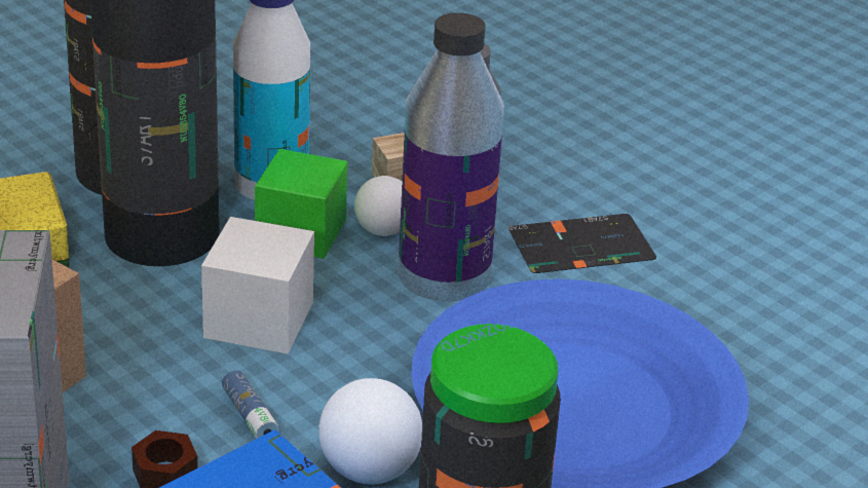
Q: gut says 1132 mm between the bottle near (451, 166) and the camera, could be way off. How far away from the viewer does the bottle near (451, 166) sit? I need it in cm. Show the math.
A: True size ≈ 5.8 cm
Edge pixels: (403, 153), (500, 160)
Size in the image = √((500 − 403)² + (160 − 153)²) = 97 px
Focal length ≈ 1760 px
Depth = focal length × true size / size in the image = 1760 × 5.8 / 97 = 105.2 cm
